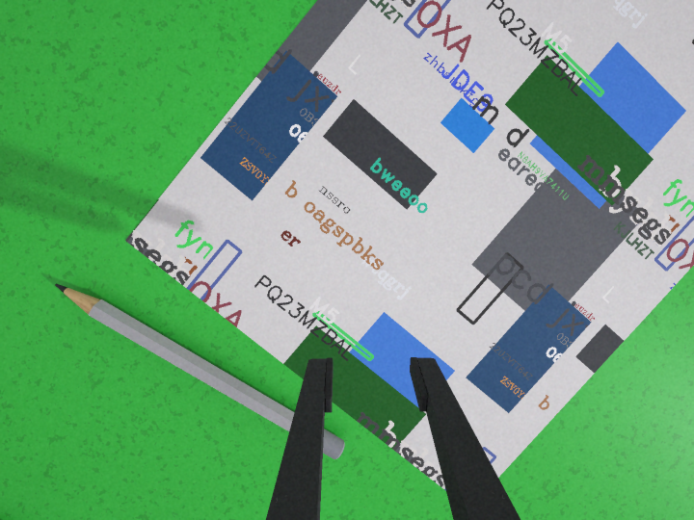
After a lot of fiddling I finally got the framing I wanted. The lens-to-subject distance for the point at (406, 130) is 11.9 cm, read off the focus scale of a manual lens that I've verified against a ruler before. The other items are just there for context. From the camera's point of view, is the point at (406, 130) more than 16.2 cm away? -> Nope.
